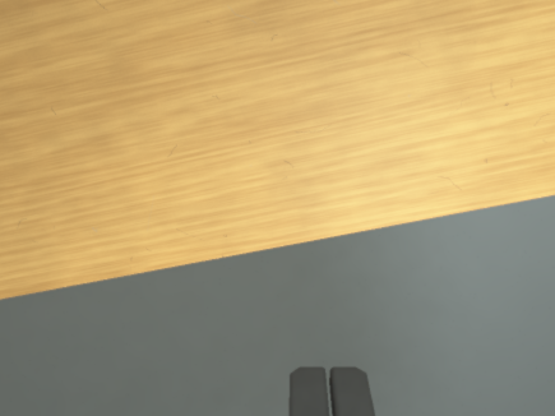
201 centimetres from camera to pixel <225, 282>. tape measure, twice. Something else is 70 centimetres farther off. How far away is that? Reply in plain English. That comes to 271 centimetres.
